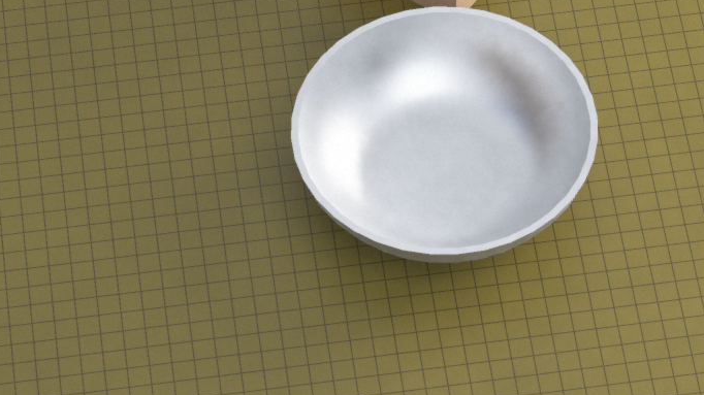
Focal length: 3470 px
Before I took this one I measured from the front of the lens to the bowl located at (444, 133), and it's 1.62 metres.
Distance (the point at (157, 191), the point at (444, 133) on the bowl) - 0.14 metres
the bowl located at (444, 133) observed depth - 1.62 metres
